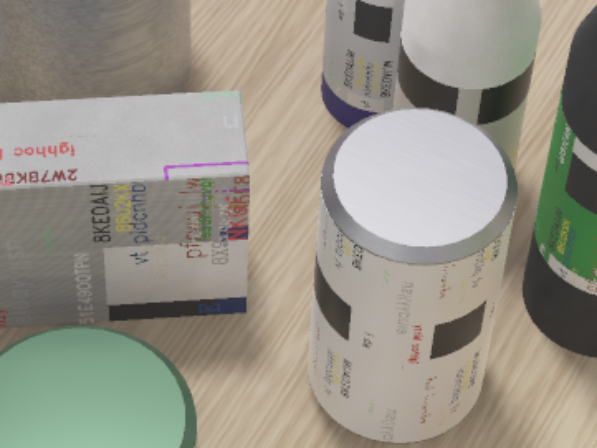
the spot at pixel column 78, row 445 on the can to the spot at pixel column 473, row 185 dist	16.7 centimetres
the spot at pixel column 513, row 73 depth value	81.7 centimetres
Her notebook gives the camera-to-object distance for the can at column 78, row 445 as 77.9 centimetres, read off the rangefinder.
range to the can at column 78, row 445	77.9 centimetres
